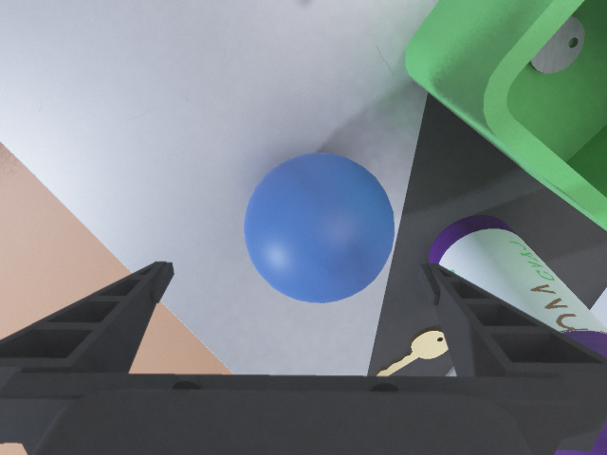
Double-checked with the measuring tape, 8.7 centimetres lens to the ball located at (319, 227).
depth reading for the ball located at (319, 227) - 8.7 centimetres.
